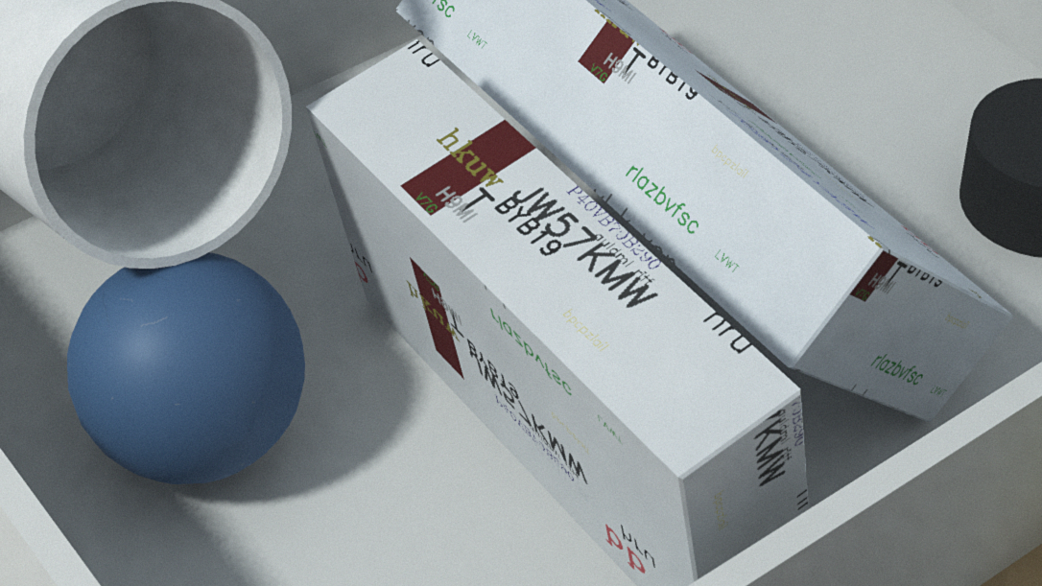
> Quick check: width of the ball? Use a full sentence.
Width-wise, the ball comes in at 0.065 metres.
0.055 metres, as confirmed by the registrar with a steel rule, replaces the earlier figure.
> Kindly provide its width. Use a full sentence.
The ball measures 0.055 metres across.
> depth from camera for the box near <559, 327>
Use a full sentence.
Measured from the camera, the box near <559, 327> is 0.467 metres away.
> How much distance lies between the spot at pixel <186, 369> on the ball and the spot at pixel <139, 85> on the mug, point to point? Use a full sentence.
The spot at pixel <186, 369> on the ball and the spot at pixel <139, 85> on the mug are 0.11 metres apart.
